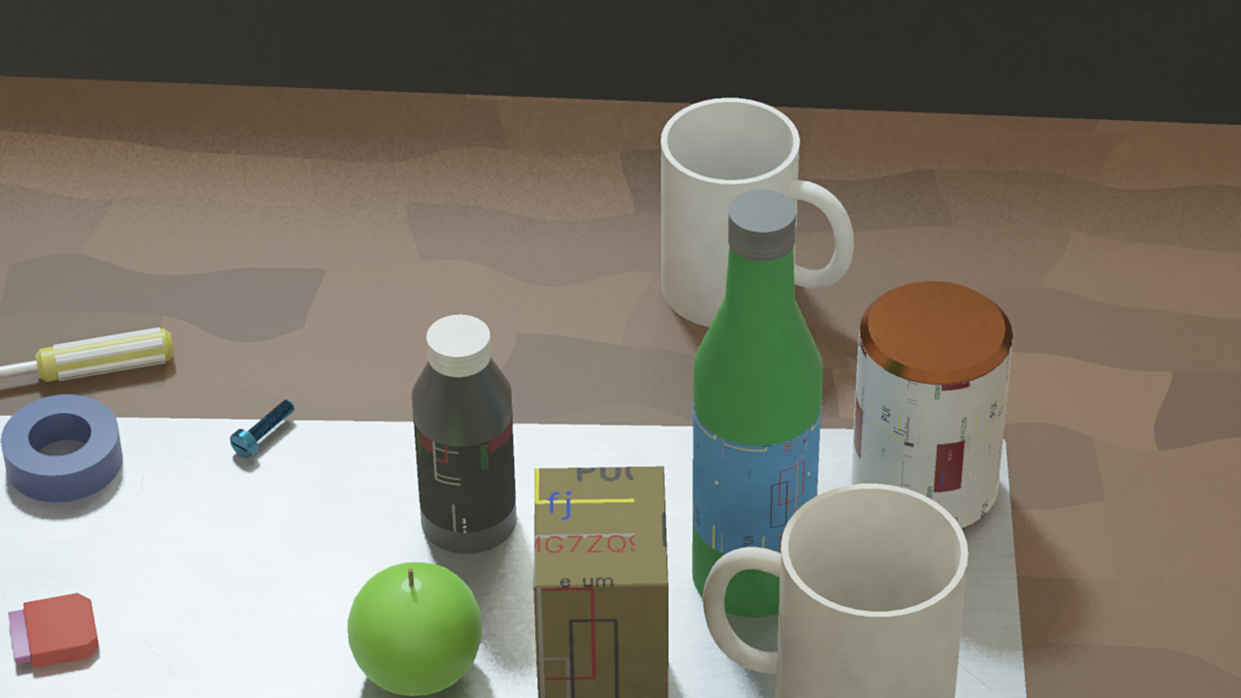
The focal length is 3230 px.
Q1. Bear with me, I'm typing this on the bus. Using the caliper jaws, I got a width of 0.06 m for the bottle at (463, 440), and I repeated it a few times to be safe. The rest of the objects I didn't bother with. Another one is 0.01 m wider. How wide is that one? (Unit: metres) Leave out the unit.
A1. 0.07

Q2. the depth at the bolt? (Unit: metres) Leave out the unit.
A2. 2.07

